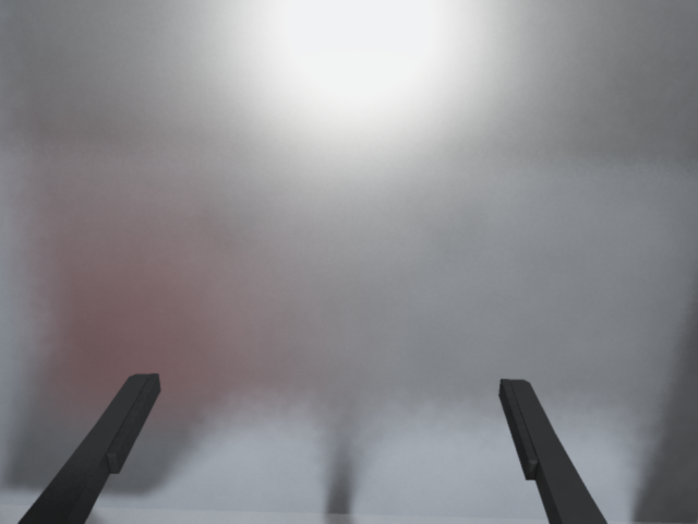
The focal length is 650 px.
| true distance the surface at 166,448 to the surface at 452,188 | 13 centimetres |
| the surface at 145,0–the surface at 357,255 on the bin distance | 8 centimetres |
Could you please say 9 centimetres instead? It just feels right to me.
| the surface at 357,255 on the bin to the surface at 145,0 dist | 8 centimetres |
